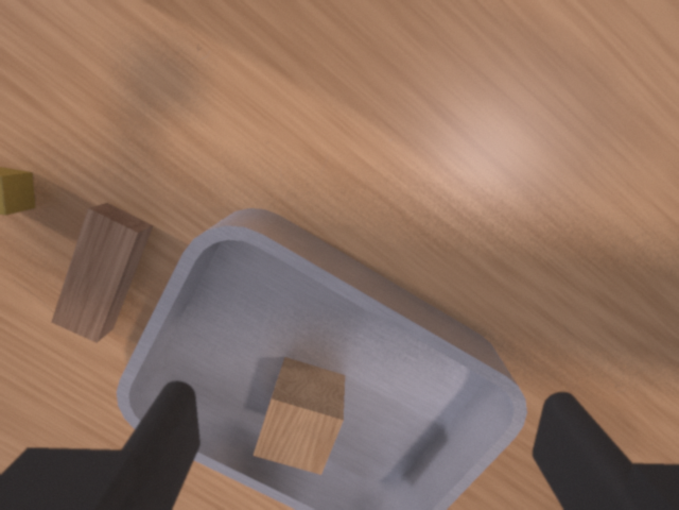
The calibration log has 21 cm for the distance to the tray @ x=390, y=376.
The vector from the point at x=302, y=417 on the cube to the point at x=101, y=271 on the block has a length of 11.8 cm.
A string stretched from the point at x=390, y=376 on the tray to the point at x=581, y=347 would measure 10.1 cm.
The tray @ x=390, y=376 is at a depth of 21 cm.
